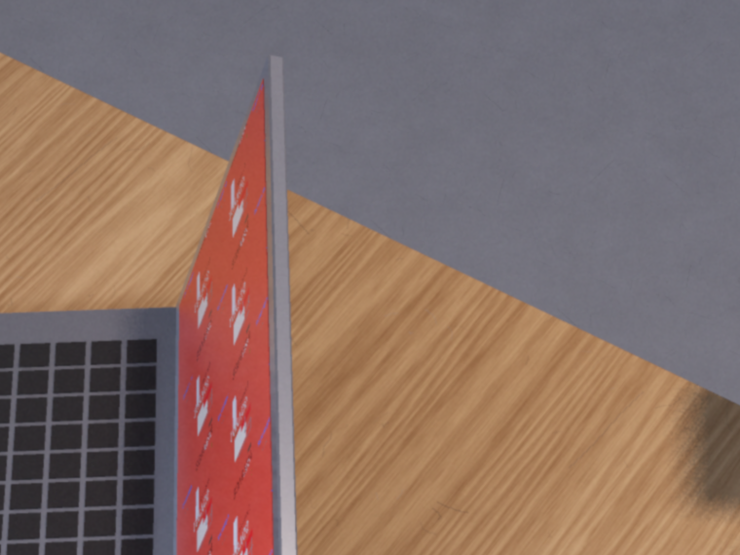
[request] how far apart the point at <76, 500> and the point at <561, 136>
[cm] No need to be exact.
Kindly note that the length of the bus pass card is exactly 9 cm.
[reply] 156
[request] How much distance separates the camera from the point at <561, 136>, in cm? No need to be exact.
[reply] 283
